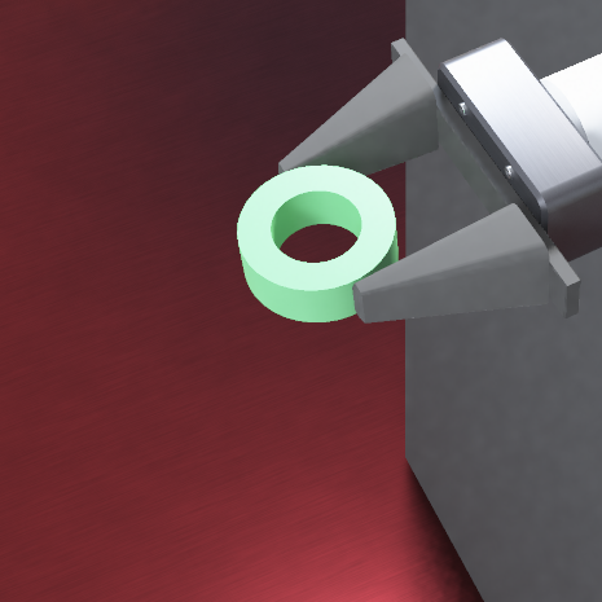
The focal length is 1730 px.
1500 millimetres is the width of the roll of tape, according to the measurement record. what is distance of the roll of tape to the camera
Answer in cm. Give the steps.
1500 millimetres can't be right, so I'll go by the picture.
True size ~ 5.4 cm
Opposite edges: (242, 256), (395, 231)
Size in pixels = sqrt((395 - 242)**2 + (256 - 231)**2) = 155 px
Distance = focal length * true size / size in pixels = 1730 * 5.4 / 155 = 60.3 cm
